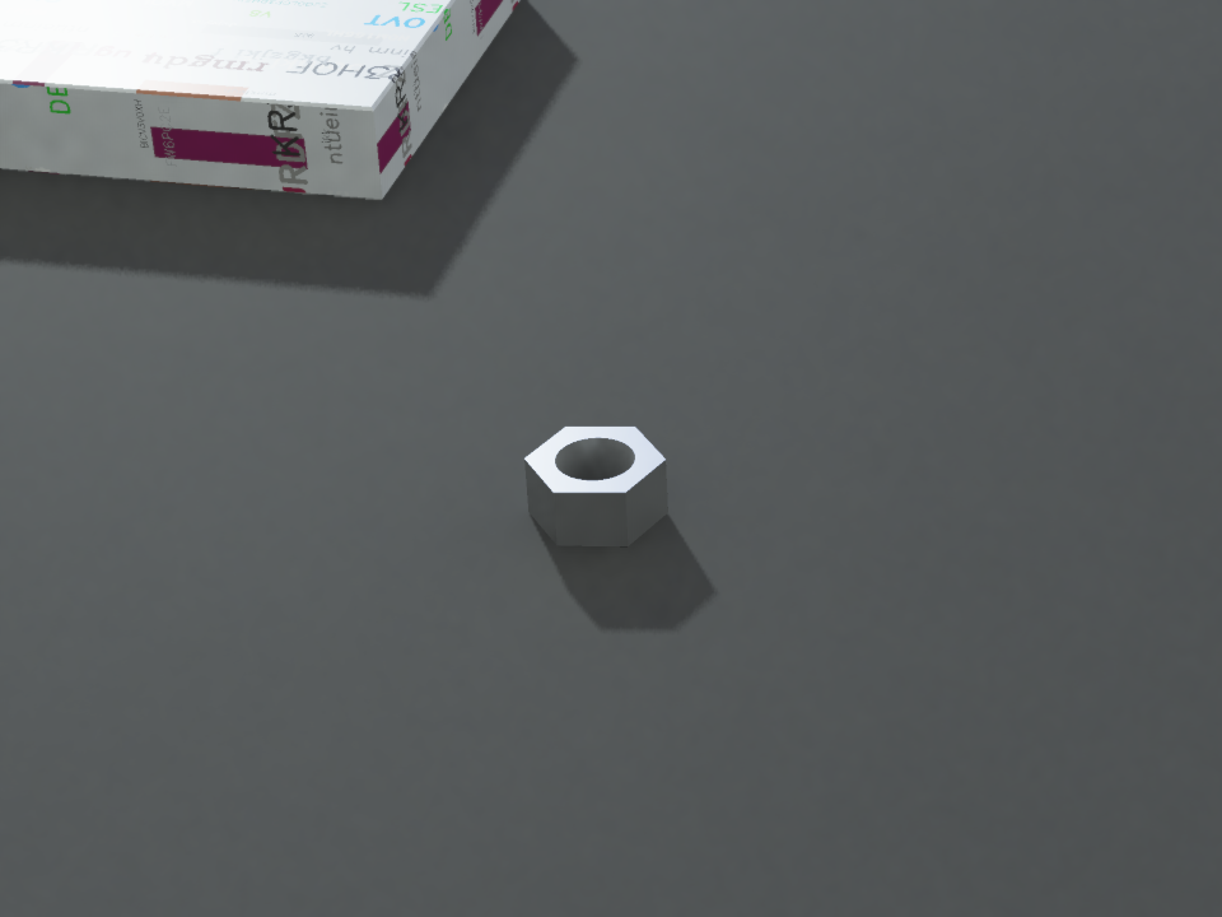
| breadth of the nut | 2.9 centimeters |
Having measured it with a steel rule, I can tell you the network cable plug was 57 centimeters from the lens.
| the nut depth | 59.3 centimeters |
